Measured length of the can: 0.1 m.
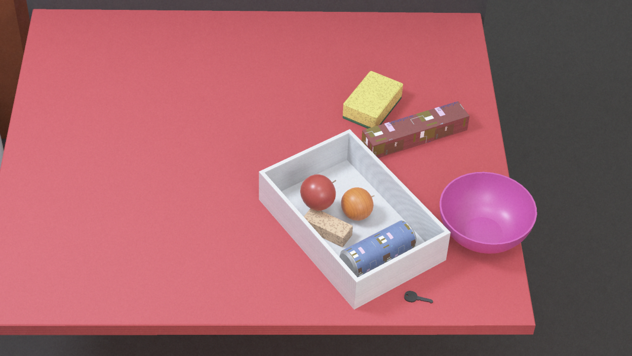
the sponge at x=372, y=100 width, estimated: 0.06 m
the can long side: 0.1 m
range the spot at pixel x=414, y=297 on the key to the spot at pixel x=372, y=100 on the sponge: 0.33 m
